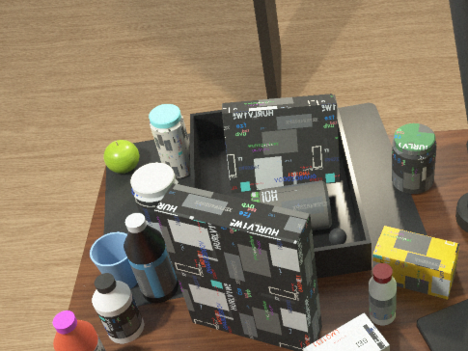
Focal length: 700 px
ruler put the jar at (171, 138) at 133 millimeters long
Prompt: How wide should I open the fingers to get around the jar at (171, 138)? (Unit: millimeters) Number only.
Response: 54

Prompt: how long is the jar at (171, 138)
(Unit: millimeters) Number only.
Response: 133

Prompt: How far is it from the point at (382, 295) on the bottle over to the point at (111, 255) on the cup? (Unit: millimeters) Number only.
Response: 427

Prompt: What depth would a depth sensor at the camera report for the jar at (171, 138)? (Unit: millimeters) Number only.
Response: 1166

